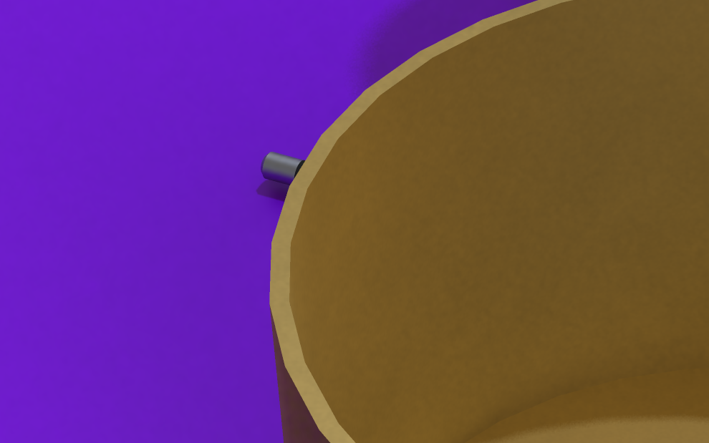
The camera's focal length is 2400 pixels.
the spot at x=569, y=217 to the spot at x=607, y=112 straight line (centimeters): 2.3
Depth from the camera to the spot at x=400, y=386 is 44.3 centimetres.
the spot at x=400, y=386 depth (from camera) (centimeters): 44.3
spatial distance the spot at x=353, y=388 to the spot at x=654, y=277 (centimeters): 7.5
